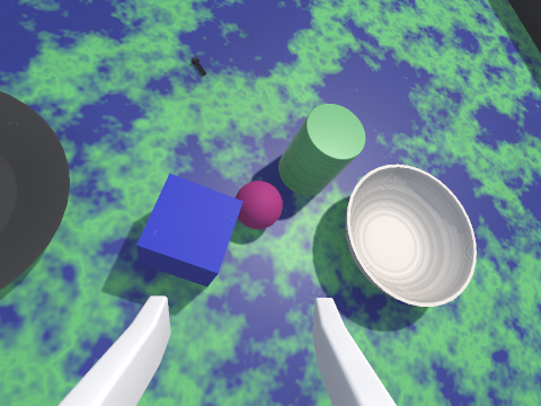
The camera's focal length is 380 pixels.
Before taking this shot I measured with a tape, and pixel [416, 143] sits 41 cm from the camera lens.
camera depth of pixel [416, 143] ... 41 cm
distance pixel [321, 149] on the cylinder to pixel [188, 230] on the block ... 11 cm
